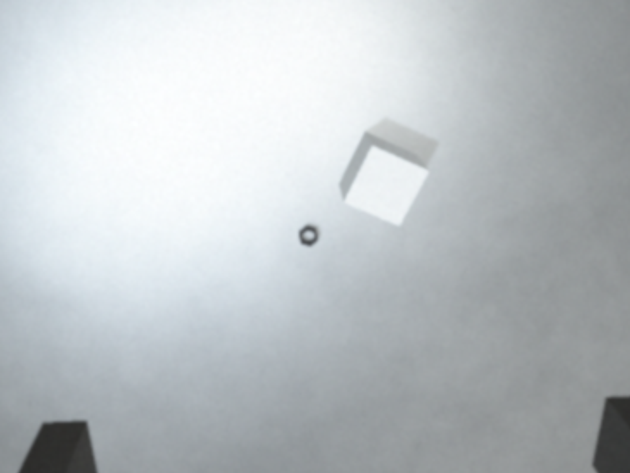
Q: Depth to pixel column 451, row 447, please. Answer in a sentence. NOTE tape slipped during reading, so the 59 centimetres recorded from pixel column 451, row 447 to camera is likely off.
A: The depth of pixel column 451, row 447 is 53.9 centimetres.
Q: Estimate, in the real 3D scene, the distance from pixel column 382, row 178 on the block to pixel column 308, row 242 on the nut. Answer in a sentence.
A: The Euclidean distance from pixel column 382, row 178 on the block to pixel column 308, row 242 on the nut measures 8 centimetres.
